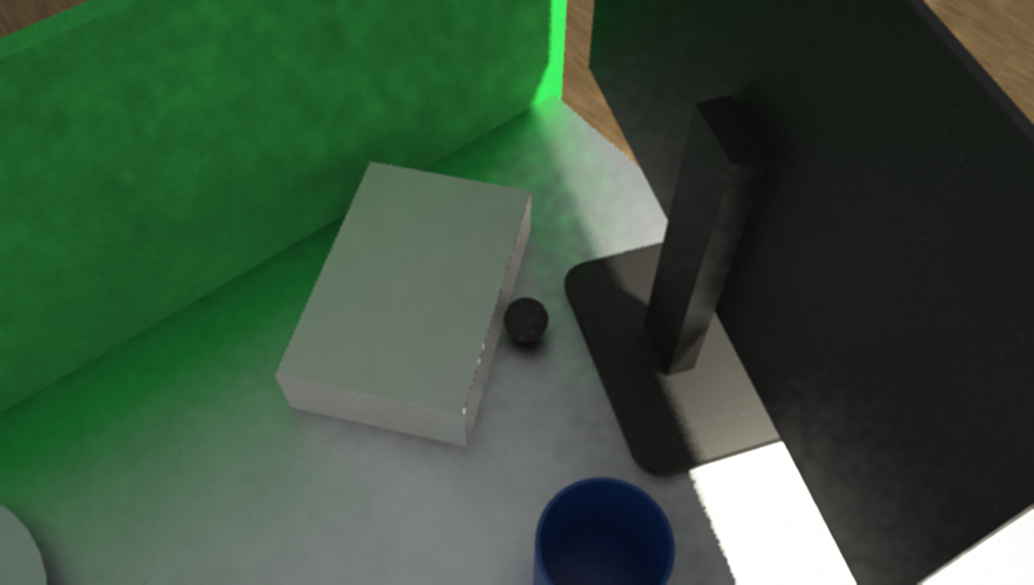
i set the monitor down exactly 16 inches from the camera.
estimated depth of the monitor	16 inches
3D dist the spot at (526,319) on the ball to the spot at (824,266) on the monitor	9.9 inches
